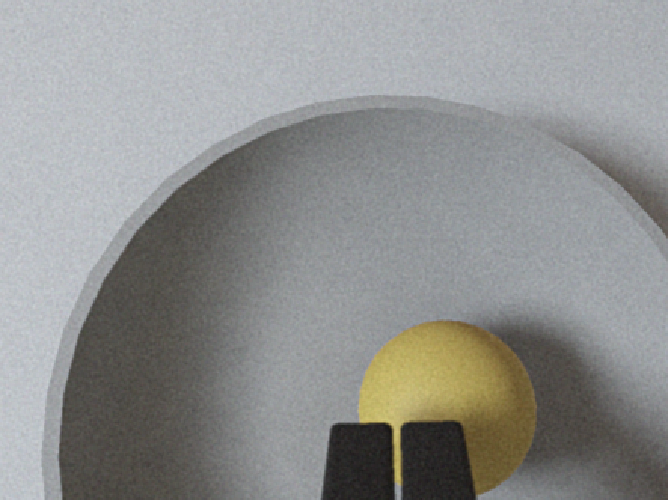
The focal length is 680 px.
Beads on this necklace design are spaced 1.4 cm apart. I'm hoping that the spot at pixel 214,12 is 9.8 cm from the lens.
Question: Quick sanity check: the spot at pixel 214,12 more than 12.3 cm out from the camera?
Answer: yes

